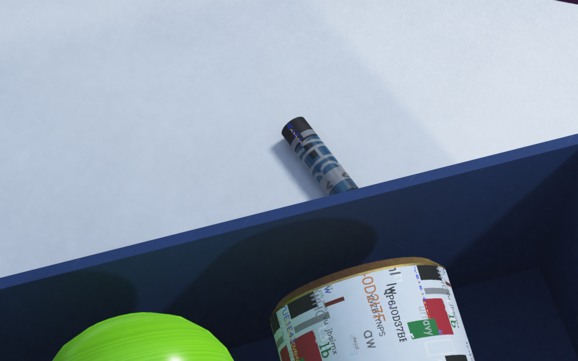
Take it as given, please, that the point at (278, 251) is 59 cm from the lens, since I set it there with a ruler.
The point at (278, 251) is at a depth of 59 cm.
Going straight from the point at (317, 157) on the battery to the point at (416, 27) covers 11 cm.
